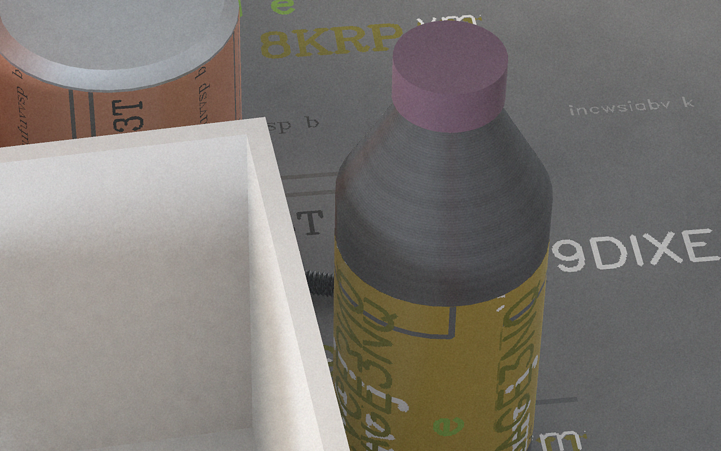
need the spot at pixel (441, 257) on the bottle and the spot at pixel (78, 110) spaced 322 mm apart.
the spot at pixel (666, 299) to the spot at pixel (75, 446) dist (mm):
194
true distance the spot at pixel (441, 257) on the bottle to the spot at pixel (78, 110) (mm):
124
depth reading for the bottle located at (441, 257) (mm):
706
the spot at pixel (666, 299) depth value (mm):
850
